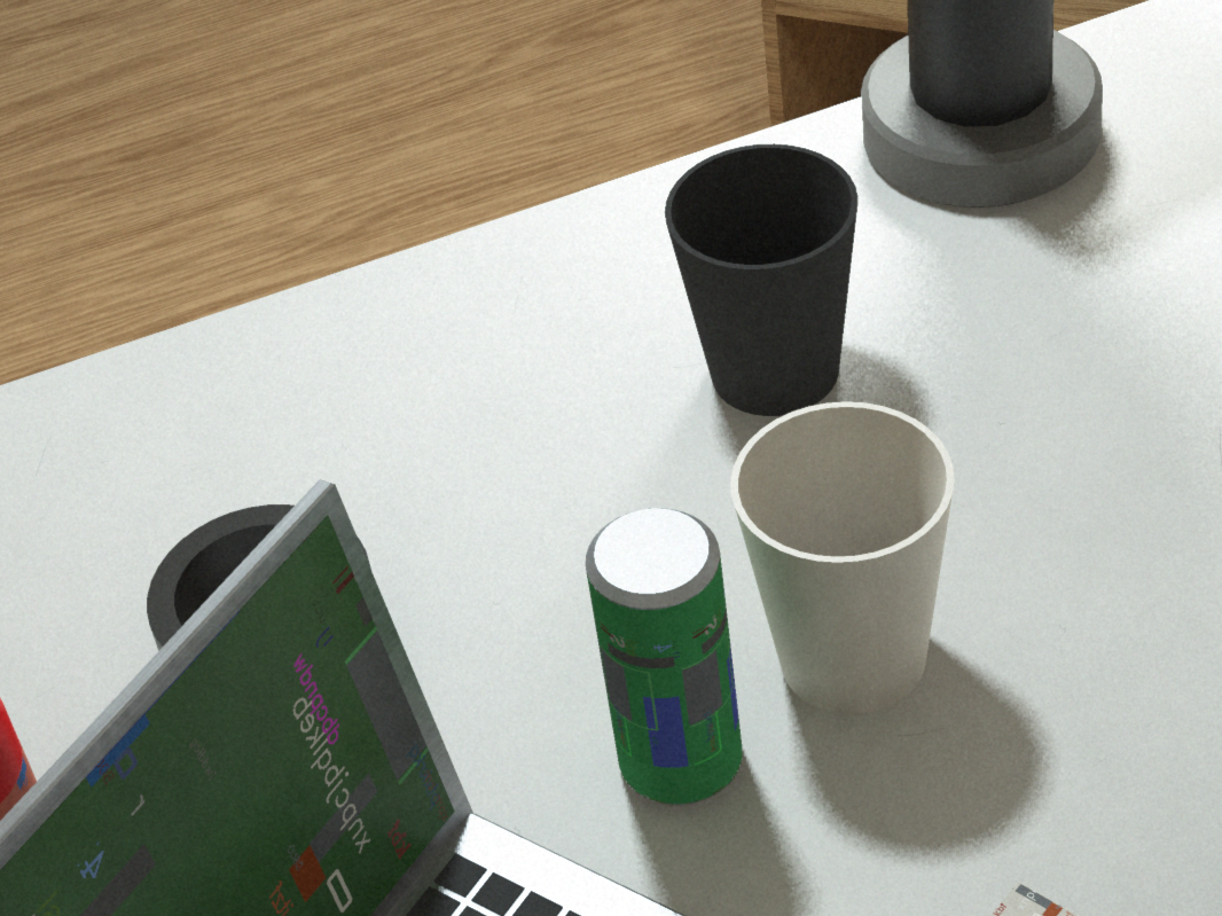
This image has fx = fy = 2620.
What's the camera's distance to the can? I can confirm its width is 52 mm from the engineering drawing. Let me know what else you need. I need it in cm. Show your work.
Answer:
True size: about 5.2 cm (from the question)
Opposite edges: (603, 667), (731, 645)
Size in pixels = sqrt((731 - 603)^2 + (667 - 645)^2) = 130 px
Depth = focal length * true size / size in pixels = 2620 * 5.2 / 130 = 104.8 cm
